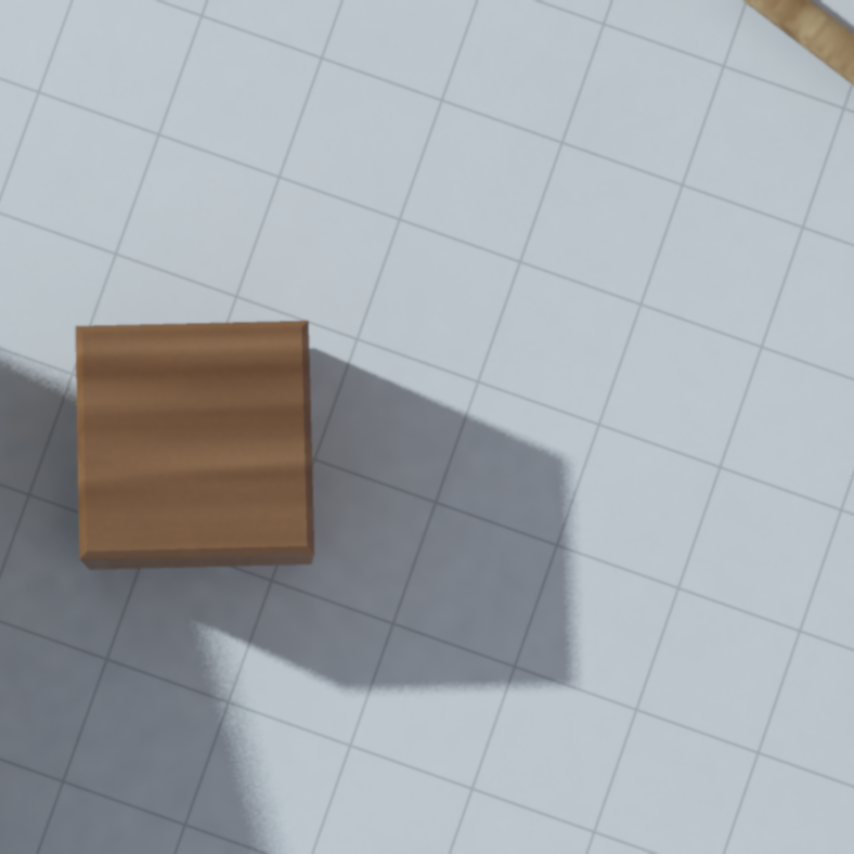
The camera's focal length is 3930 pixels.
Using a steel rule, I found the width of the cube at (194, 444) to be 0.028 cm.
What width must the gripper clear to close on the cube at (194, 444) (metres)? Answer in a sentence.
0.028 cm can't be right. It looks like about 0.028 meters.
